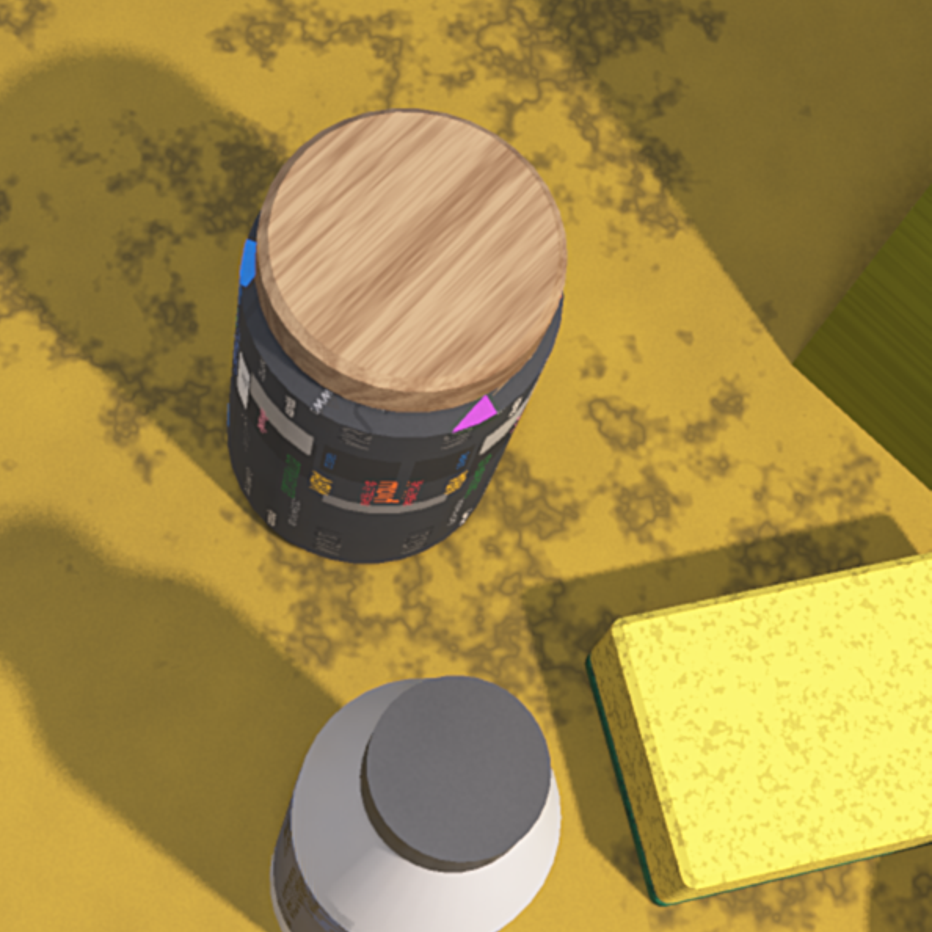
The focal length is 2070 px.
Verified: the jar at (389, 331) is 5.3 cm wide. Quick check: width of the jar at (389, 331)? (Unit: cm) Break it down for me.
Physical size ≈ 5.3 cm (your figure)
There's nothing to calculate: the width is 5.3 cm.
